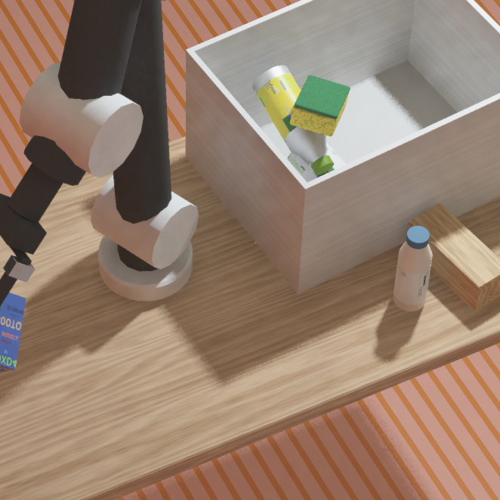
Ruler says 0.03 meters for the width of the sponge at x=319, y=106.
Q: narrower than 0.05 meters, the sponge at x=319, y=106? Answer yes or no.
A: Yes
